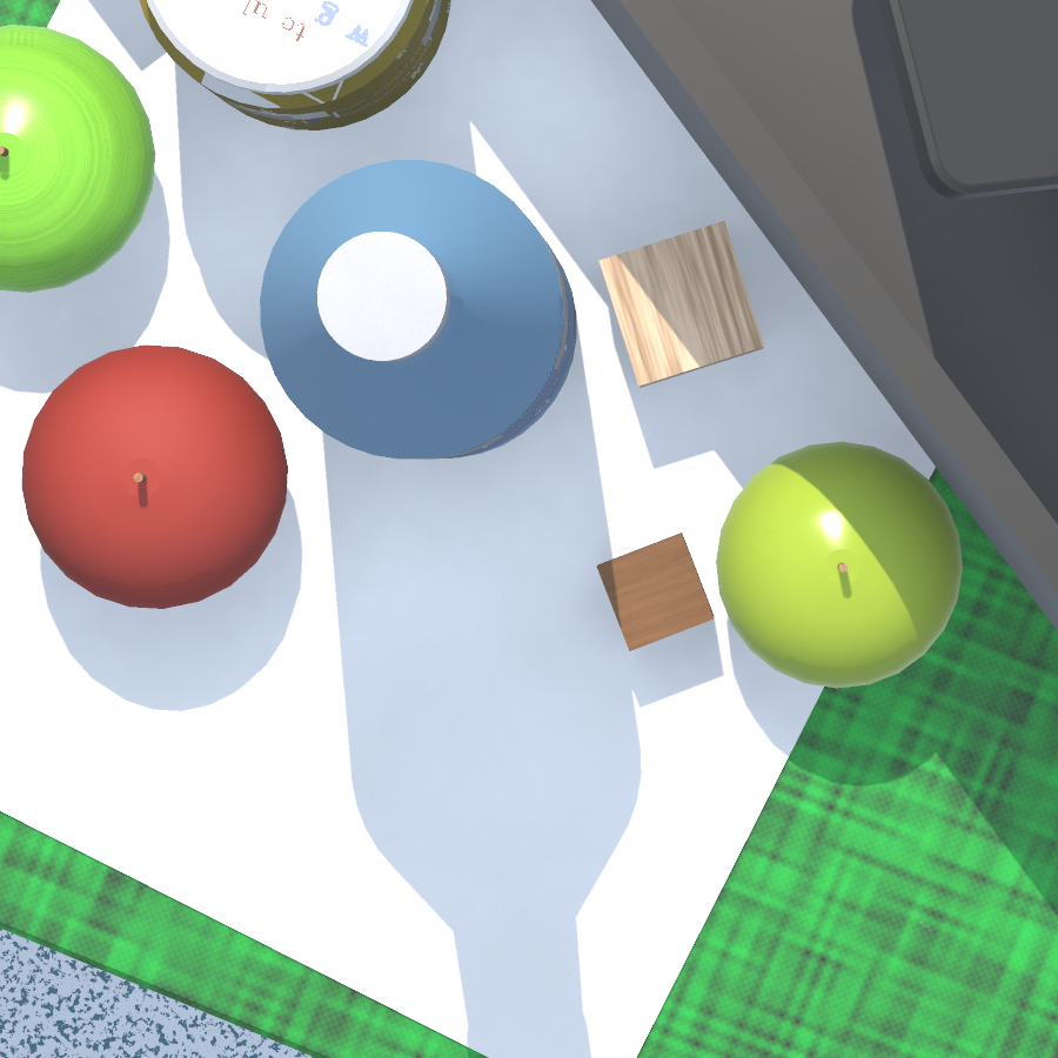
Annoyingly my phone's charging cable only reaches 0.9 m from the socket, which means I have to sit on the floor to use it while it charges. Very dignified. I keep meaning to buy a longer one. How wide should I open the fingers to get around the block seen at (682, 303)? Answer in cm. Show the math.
Depth ≈ 146.9 cm
Edge pixels: (619, 324), (744, 284)
Size in pixels = sqrt((744 - 619)^2 + (324 - 284)^2) = 131 px
Focal length ≈ 5210 px
Real size = depth * size in pixels / focal length = 146.9 * 131 / 5210 = 3.7 cm
